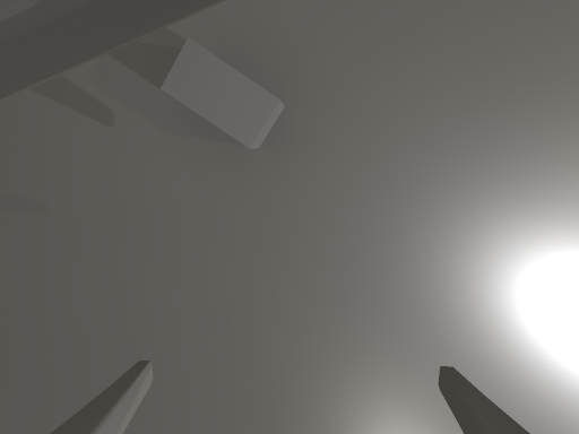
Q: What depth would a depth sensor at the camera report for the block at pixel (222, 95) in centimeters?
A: 16.4 cm
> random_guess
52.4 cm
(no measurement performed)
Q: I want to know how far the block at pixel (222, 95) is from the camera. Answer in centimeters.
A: 16.4 cm
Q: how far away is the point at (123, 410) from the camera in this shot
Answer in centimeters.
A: 8.4 cm
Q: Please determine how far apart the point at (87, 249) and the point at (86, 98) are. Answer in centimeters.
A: 8.8 cm
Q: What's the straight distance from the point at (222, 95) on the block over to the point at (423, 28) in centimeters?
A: 10.8 cm
